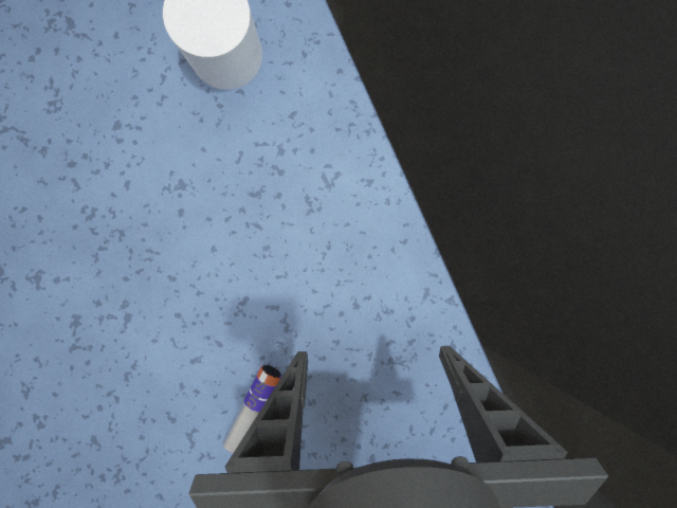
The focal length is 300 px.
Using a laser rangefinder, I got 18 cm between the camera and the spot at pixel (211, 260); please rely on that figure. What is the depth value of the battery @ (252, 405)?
16.7 cm
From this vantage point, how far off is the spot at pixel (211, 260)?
18 cm
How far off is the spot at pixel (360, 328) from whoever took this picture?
18.4 cm
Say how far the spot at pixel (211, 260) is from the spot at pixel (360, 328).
9.9 cm
